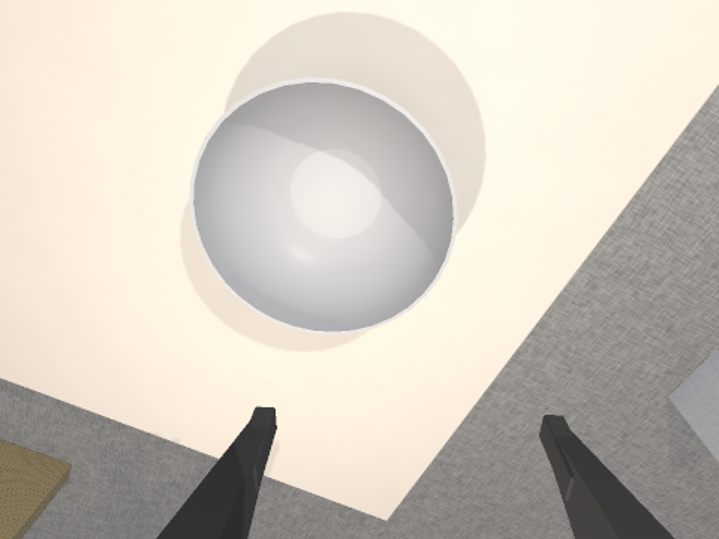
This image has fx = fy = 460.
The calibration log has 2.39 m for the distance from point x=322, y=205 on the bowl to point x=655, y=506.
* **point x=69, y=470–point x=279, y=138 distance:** 2.45 m
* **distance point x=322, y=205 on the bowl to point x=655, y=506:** 2.39 m
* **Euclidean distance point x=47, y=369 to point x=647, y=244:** 1.66 m
